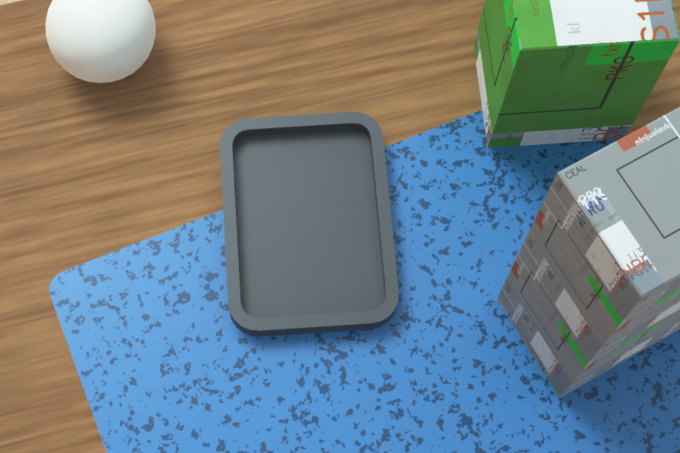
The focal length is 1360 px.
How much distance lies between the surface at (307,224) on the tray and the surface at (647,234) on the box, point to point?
22 cm.
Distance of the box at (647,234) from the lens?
50.9 cm.
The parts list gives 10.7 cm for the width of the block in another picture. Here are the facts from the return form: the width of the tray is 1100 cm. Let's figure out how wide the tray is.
About 8.4 cm, going by the photo. Is 1100 cm a typo?
